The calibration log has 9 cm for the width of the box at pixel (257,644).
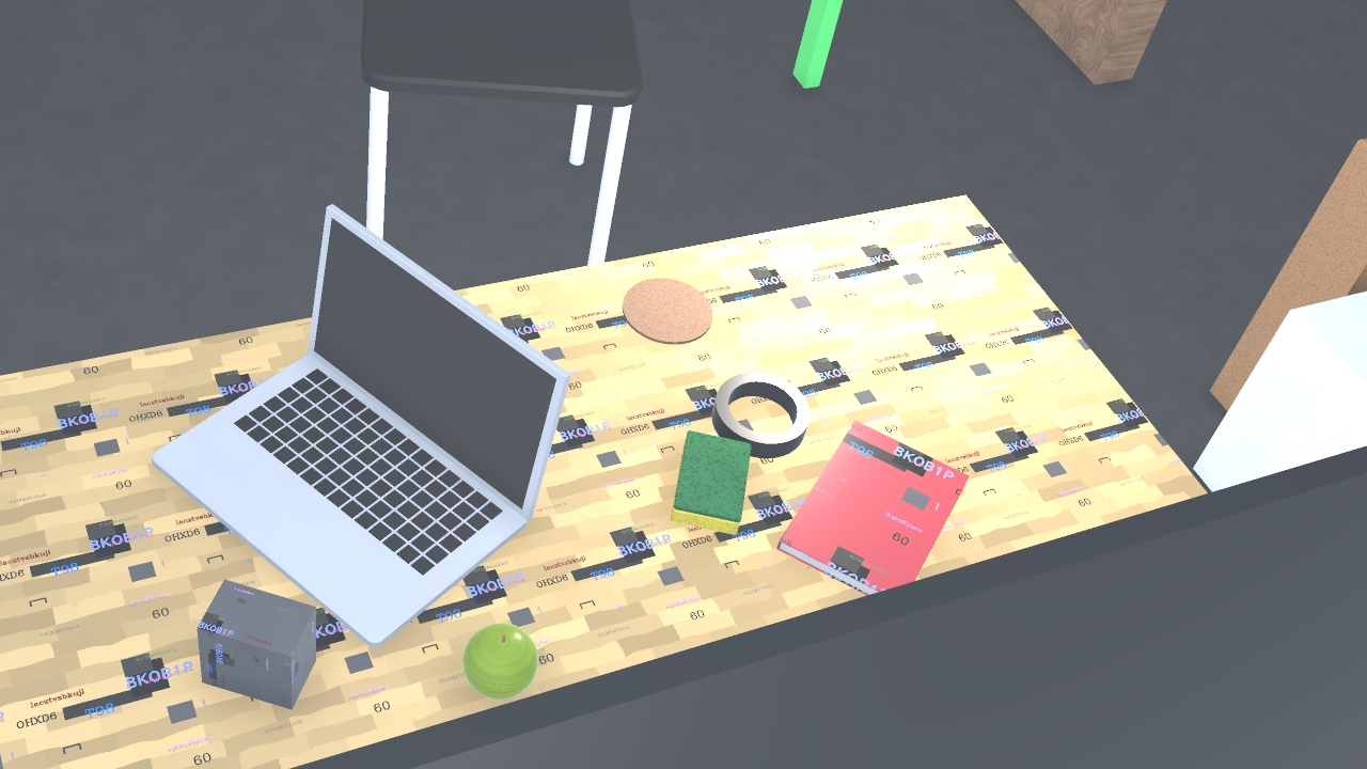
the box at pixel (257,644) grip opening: 9 cm
